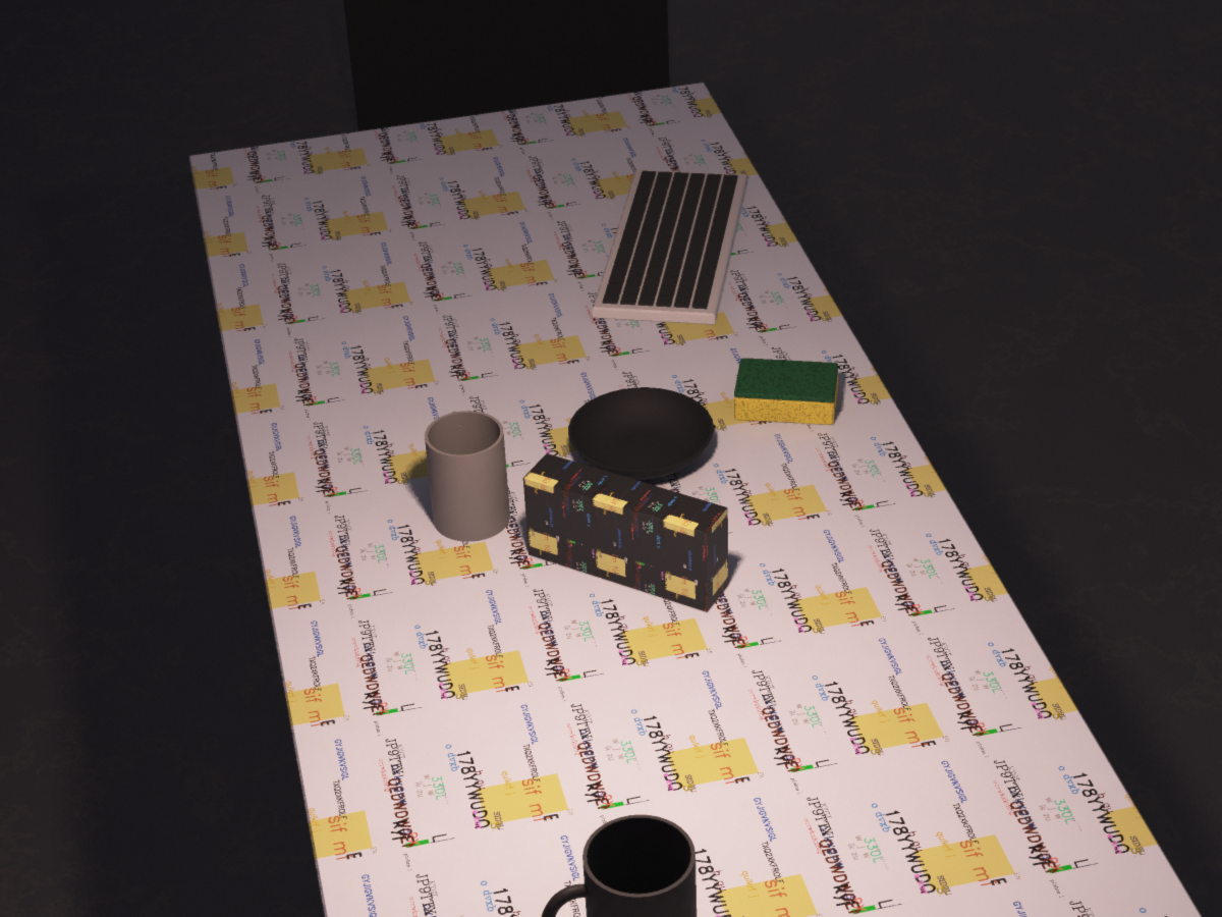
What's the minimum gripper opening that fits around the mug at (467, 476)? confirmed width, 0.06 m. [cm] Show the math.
Physical size ≈ 6.0 cm (from the question)
There's nothing to calculate: the width is 6.0 cm.
